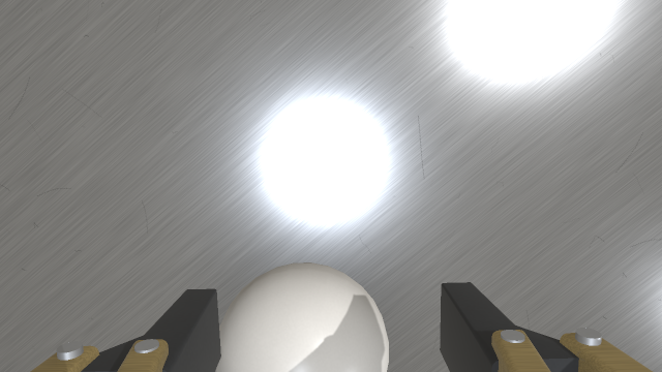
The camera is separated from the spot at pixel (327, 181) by 8 inches.
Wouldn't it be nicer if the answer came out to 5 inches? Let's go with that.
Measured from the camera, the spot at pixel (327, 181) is 8 inches away.
